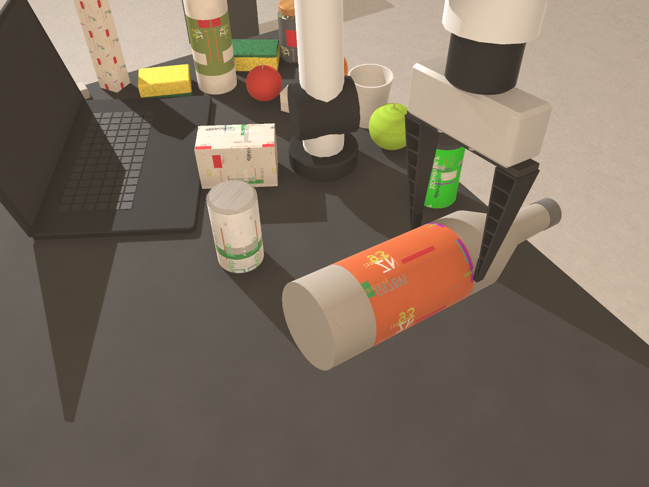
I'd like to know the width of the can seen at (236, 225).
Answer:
Roughly 6.4 cm.
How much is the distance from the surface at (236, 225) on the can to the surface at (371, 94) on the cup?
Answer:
Roughly 38.8 cm.
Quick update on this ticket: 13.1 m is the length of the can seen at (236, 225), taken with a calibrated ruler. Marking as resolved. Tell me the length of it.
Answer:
It looks closer to 13.1 cm, so I'd double-check that 13.1 m.
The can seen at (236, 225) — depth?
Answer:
Roughly 80.1 cm.
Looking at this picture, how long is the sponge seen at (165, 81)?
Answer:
Roughly 9.9 cm.
